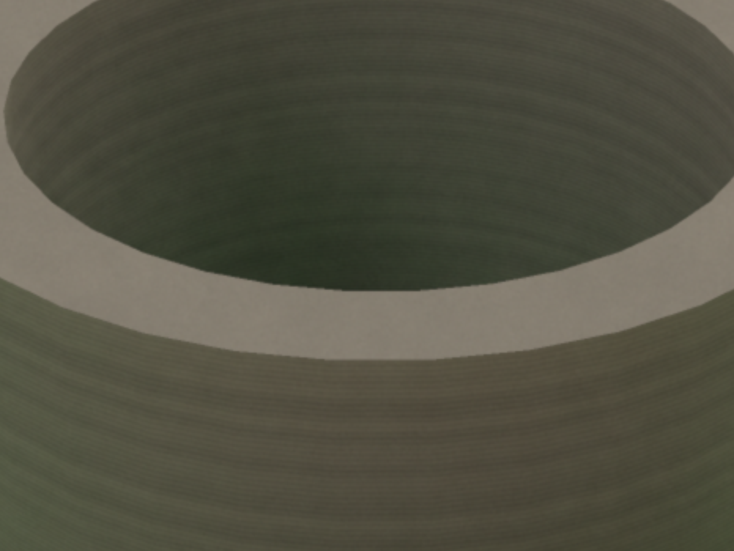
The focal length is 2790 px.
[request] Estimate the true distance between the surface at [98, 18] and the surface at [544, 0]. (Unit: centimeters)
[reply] 5 cm.
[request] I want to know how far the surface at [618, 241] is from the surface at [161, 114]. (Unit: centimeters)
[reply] 5.5 cm.
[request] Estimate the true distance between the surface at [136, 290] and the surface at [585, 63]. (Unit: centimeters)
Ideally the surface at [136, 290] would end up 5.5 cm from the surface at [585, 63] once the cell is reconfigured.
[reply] 8.2 cm.
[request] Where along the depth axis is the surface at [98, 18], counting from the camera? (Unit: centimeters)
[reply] 30.3 cm.
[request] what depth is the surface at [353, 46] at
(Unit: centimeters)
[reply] 32.2 cm.
